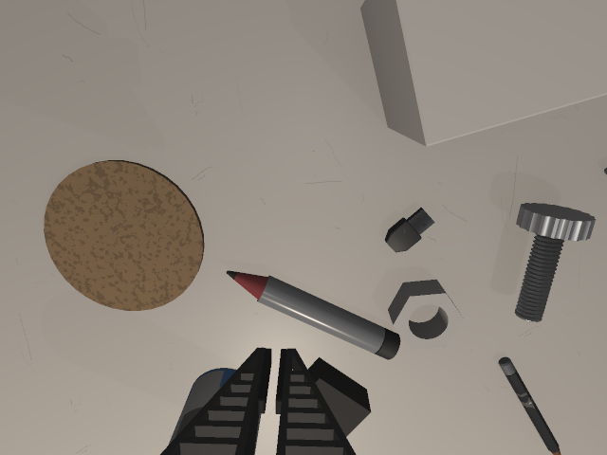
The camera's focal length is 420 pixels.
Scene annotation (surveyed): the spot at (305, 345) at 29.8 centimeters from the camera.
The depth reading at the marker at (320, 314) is 27 centimeters.
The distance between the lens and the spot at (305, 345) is 29.8 centimeters.
